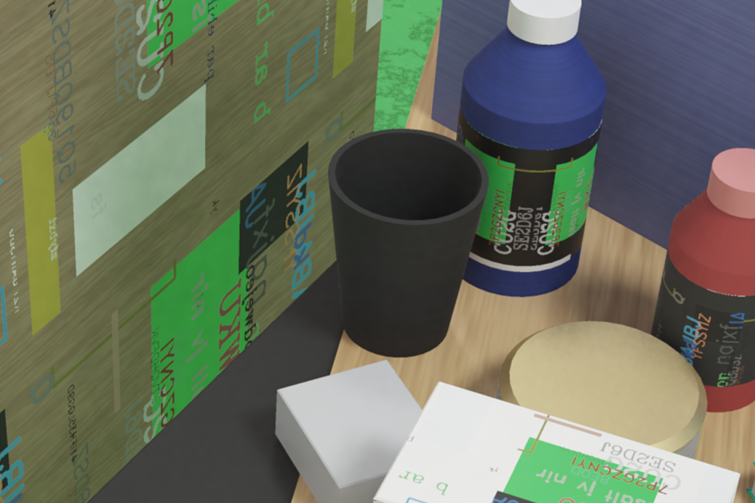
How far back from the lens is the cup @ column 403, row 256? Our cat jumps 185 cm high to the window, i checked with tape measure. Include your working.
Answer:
Physical size: about 5.9 cm
Opposite edges: (335, 249), (474, 235)
Size in the image = sqrt((474 - 335)^2 + (249 - 235)^2) = 140 px
Focal length: about 2000 px
Distance = focal length * physical size / size in the image = 2000 * 5.9 / 140 = 84.3 cm
